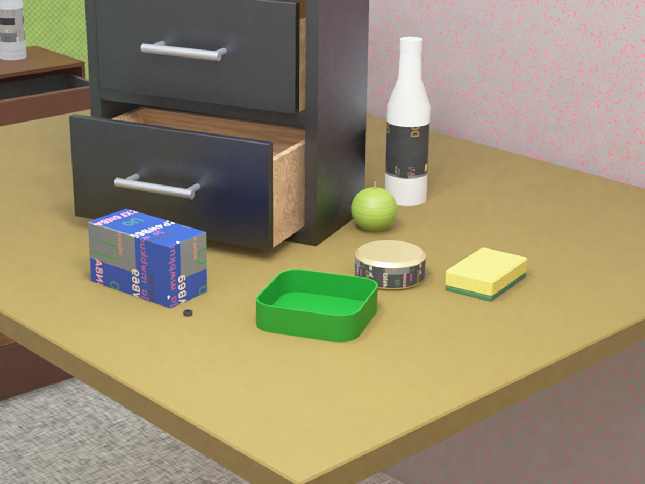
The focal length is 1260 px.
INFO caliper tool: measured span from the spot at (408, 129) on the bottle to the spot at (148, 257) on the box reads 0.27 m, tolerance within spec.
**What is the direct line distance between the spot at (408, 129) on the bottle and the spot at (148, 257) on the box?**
0.27 m

